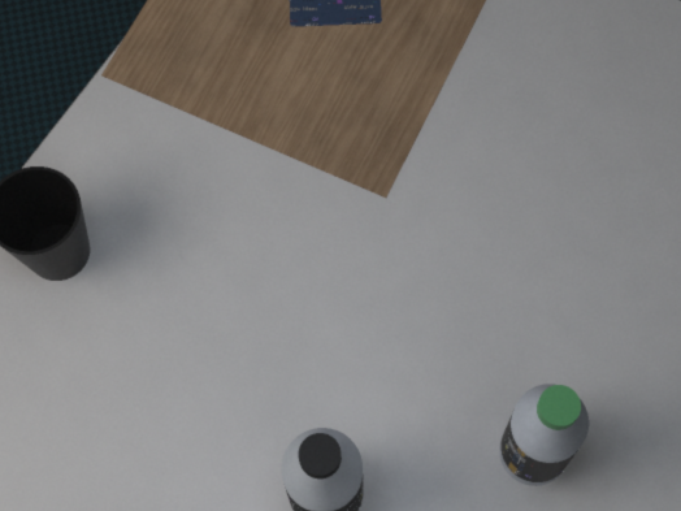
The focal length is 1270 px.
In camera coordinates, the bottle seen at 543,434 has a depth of 36 inches.
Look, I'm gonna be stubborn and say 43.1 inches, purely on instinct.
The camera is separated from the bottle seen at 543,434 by 36 inches.
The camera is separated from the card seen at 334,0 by 47.1 inches.
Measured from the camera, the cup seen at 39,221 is 43.4 inches away.
